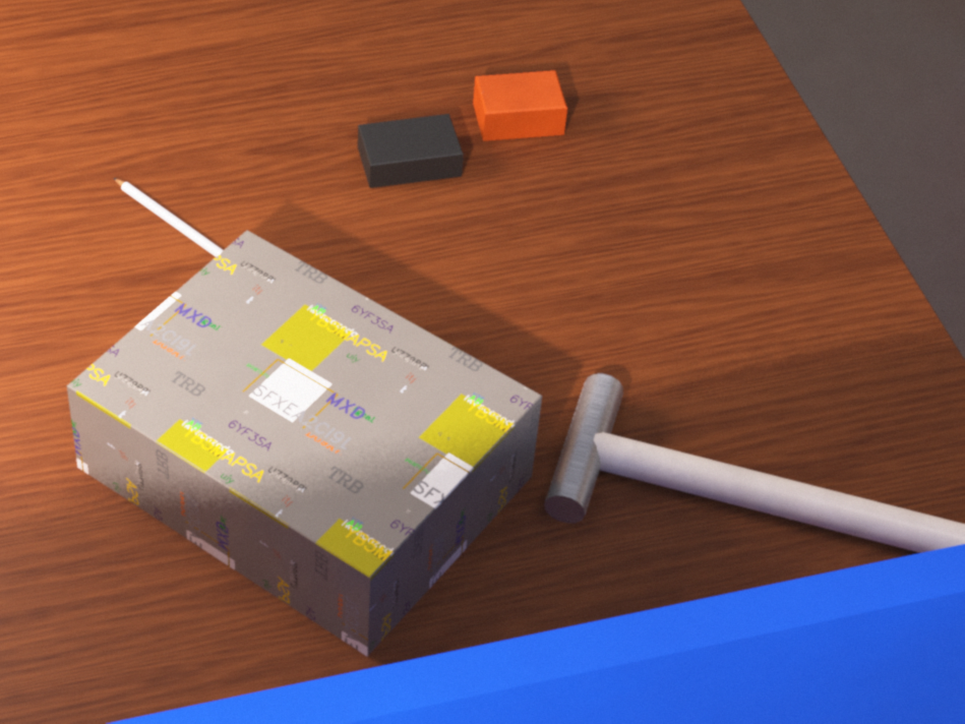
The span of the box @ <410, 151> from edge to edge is 5 centimeters.
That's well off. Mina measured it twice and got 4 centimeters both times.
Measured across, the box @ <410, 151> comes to 4 centimeters.
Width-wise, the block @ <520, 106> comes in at 5 centimeters.
